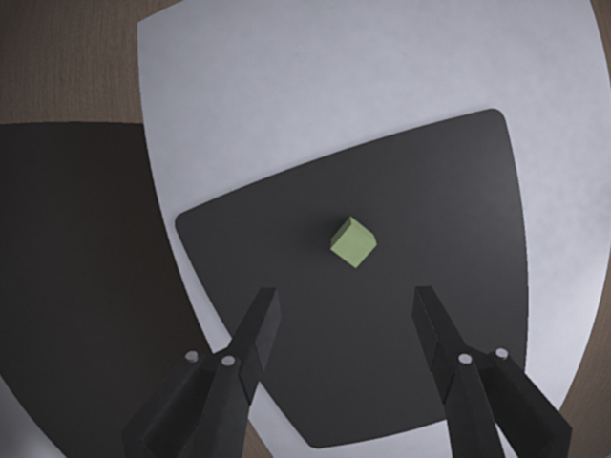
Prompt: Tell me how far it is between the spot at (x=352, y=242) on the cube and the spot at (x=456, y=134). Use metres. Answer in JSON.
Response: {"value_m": 0.126}

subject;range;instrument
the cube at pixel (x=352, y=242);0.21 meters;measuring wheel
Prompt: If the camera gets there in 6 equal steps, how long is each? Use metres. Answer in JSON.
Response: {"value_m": 0.035}

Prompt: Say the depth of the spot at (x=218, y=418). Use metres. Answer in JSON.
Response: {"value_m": 0.066}

